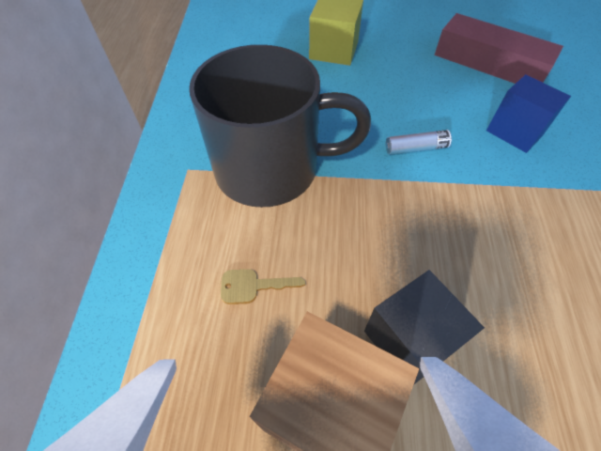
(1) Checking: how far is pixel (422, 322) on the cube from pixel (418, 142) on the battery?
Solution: about 16.1 cm
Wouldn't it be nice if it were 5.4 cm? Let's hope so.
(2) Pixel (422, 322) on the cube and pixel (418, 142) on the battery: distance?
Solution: about 16.1 cm
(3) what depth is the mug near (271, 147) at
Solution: about 23 cm
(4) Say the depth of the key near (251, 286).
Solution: about 24.1 cm
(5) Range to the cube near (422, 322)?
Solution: about 19.1 cm
